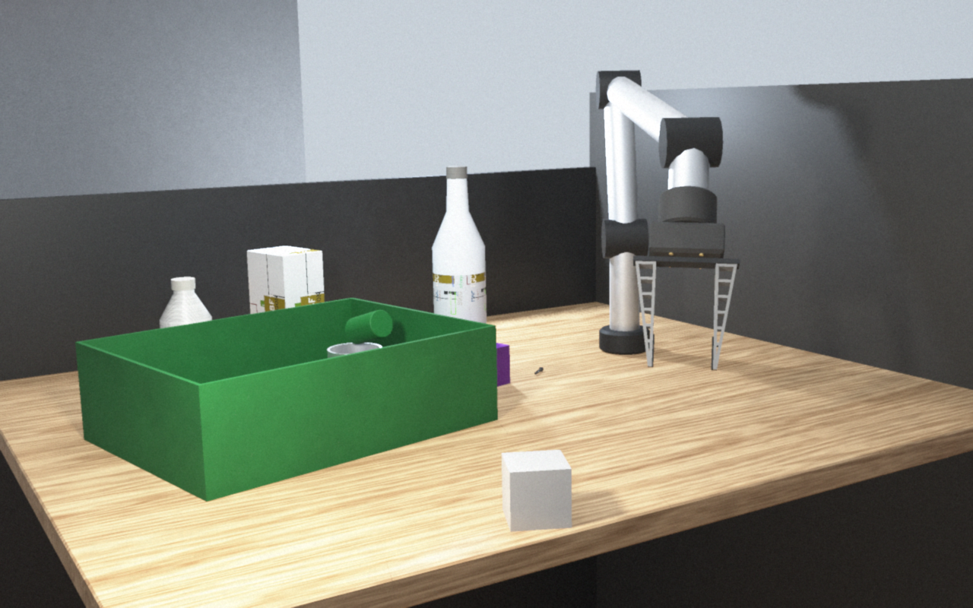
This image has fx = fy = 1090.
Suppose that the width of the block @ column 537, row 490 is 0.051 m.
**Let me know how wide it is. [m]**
0.051

